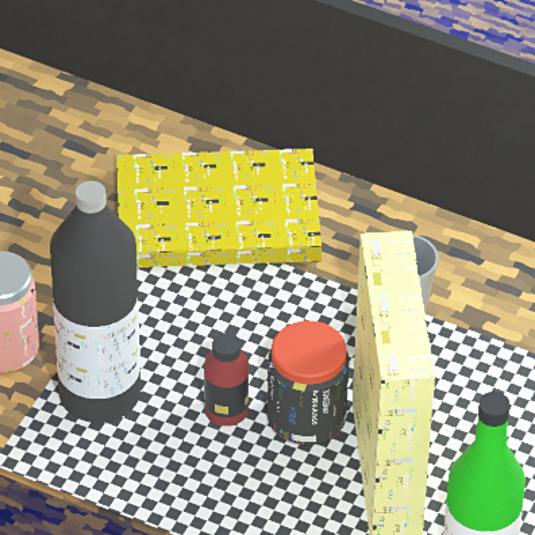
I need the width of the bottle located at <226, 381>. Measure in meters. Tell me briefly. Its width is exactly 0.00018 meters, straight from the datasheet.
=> About 0.05 meters, going by the photo. Is 0.00018 meters a typo?
